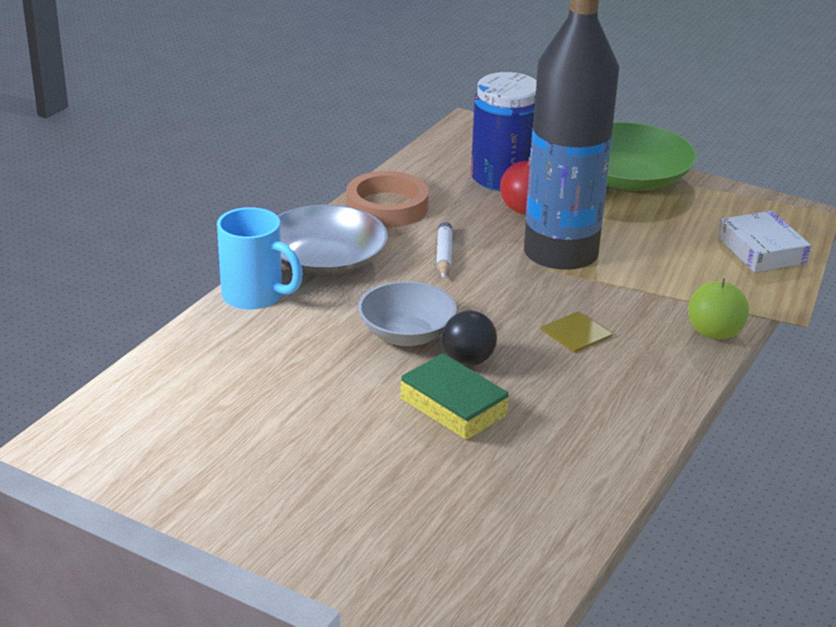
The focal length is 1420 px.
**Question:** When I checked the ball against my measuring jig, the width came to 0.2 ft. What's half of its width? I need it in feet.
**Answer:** 0.1 ft.

